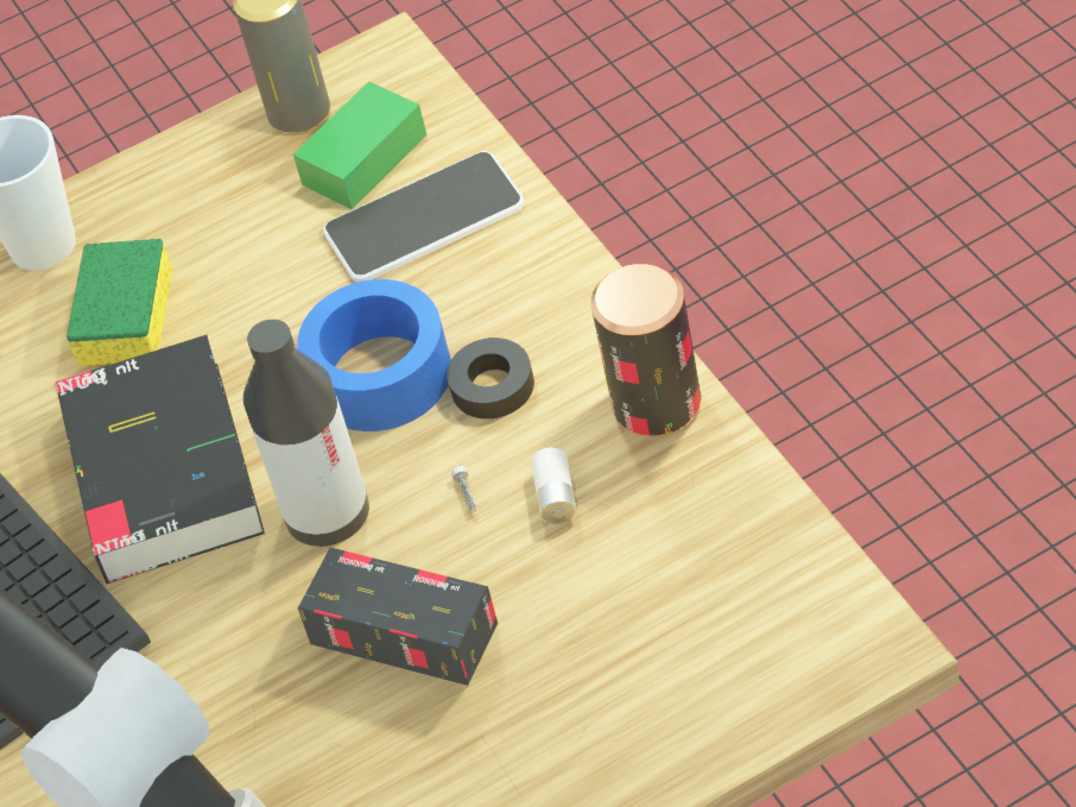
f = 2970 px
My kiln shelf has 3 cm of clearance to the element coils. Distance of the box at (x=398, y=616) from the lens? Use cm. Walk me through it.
Real size: about 6.9 cm
Edges: (385, 664), (410, 567)
Size in the image = sqrt((410 - 385)^2 + (664 - 567)^2) = 100 px
Distance from the camera = focal length * real size / size in the image = 2970 * 6.9 / 100 = 204.9 cm
